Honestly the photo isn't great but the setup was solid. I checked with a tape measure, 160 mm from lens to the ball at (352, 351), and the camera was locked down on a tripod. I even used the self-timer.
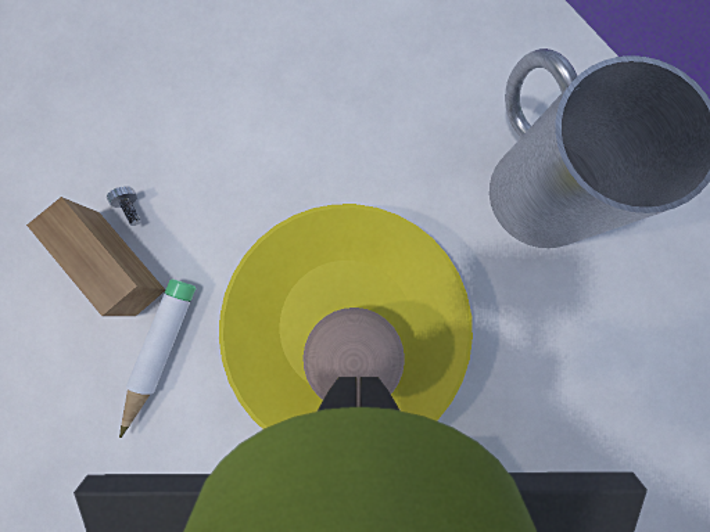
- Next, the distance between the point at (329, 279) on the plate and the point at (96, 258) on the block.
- 111 mm
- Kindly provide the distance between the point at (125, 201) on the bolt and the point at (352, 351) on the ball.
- 148 mm
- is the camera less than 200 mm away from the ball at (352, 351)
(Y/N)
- Y
